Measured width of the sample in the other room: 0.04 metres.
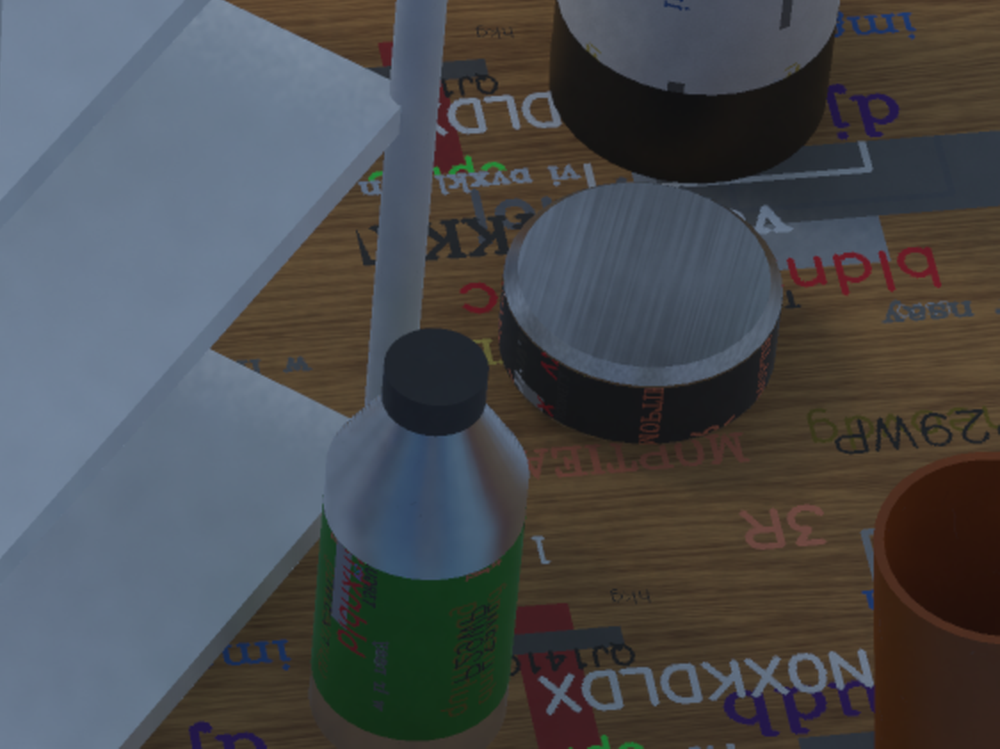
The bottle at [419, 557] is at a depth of 2.63 metres.
